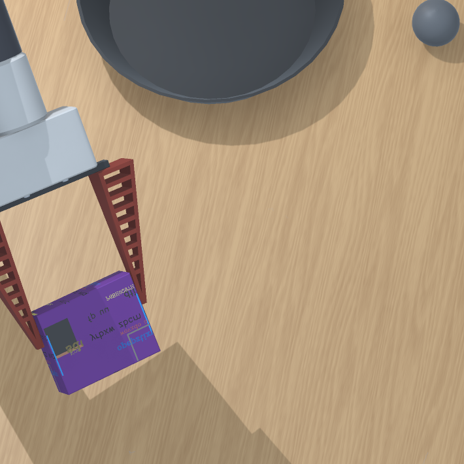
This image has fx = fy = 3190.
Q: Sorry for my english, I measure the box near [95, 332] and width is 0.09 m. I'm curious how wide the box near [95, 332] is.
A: In reality, the box near [95, 332] is 0.09 m wide.
